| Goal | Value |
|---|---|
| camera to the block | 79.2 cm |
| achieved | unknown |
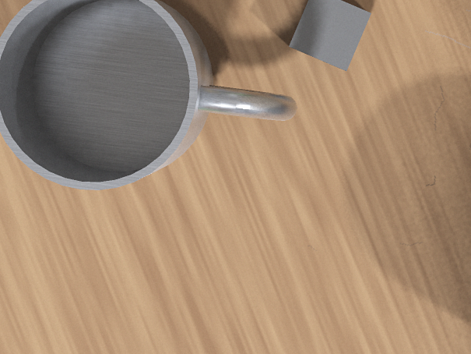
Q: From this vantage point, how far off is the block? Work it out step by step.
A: True span ≈ 2.5 cm
Edges: (301, 17), (358, 42)
Span in the image = √((358 - 301)² + (42 - 17)²) = 62 px
Focal length ≈ 2470 px
Distance = focal length × true span / span in the image = 2470 × 2.5 / 62 = 99.6 cm
